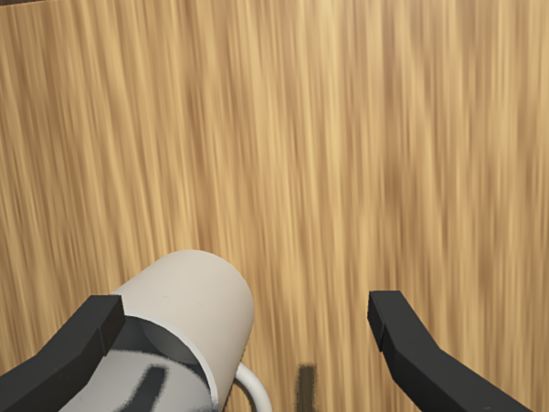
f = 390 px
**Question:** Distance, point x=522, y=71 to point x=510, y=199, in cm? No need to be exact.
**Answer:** 8cm

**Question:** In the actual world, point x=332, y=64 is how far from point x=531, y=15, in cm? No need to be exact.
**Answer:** 12cm

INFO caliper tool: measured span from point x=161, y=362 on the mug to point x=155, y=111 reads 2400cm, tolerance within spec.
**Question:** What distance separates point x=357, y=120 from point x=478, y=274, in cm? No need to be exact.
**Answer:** 13cm

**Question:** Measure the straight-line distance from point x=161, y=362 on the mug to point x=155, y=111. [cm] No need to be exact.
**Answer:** It looks closer to 17cm, so I'd double-check that 2400cm.

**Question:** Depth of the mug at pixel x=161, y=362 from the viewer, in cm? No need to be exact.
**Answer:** 27cm

